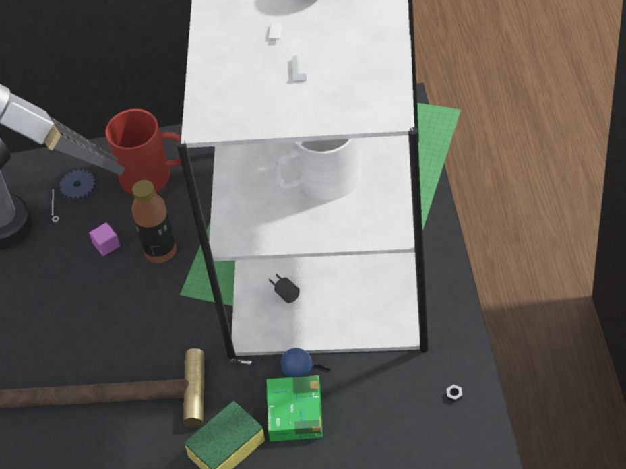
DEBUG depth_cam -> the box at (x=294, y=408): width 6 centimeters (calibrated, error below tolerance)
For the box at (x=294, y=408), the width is 6 centimeters.
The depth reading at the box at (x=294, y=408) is 174 centimeters.
